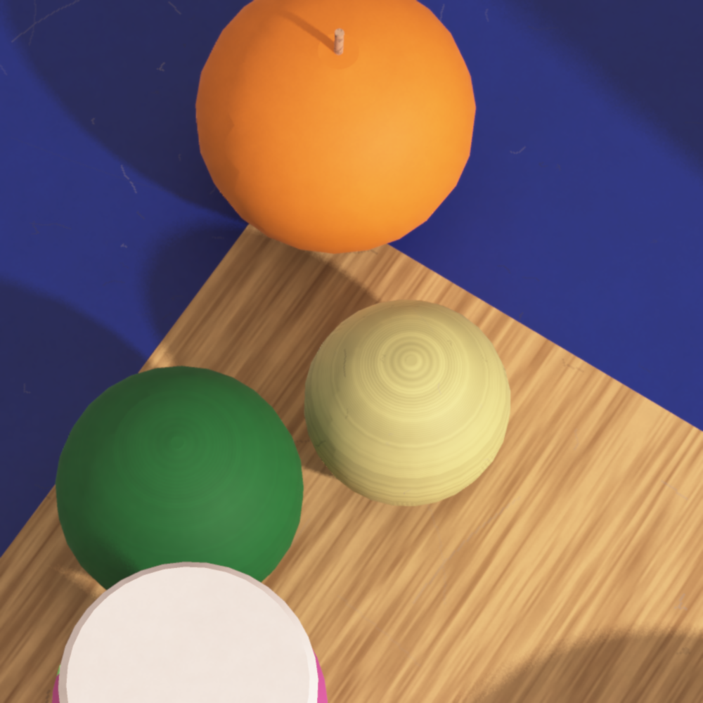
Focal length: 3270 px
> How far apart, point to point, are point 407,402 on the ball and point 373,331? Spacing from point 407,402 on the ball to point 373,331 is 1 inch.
1 inch
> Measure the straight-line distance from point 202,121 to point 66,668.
9 inches
